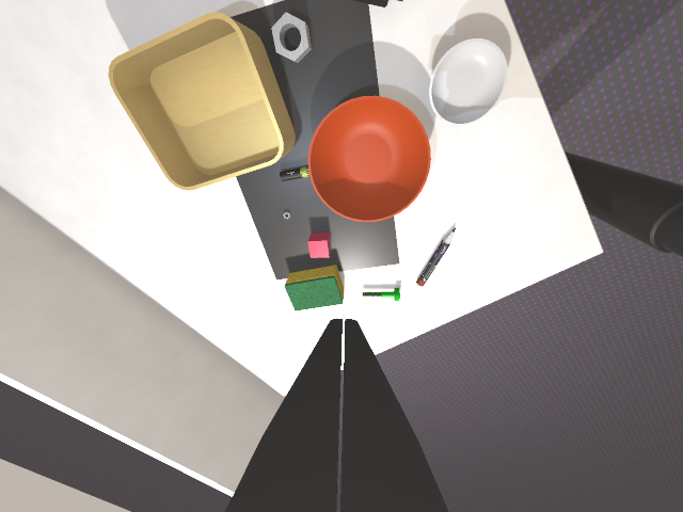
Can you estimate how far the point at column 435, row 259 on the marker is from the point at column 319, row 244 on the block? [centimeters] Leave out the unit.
19.1
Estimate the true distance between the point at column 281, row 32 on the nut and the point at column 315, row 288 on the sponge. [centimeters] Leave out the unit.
34.5
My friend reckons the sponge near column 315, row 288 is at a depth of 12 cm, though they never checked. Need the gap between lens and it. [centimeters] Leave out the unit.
46.3
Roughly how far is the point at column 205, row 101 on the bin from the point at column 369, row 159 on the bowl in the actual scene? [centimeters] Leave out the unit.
23.2
